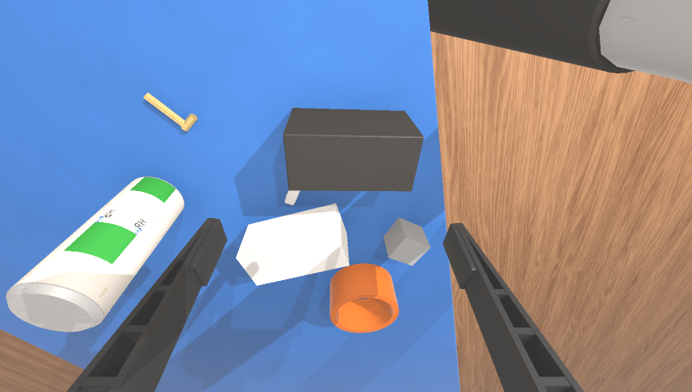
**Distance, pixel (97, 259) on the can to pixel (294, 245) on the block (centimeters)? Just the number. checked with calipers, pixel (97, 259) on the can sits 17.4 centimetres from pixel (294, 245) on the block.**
17.4

